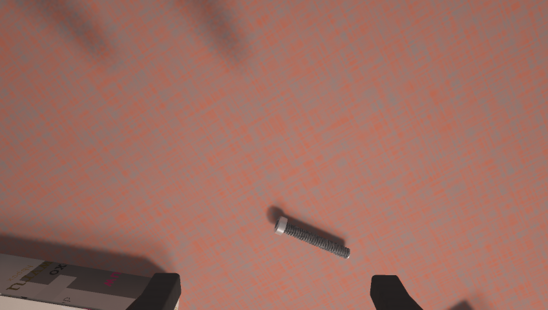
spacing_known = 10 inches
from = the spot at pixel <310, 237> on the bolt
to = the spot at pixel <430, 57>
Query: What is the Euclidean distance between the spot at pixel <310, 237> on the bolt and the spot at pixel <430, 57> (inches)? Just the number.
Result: 10
